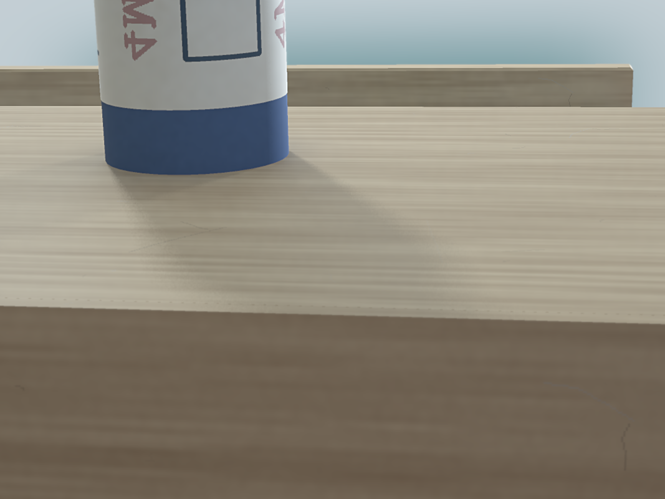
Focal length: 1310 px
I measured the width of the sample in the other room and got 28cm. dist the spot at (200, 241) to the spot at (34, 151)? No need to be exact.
10cm

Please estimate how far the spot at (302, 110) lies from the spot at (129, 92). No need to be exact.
9cm

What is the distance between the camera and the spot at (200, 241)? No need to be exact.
24cm

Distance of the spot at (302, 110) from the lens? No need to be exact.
38cm

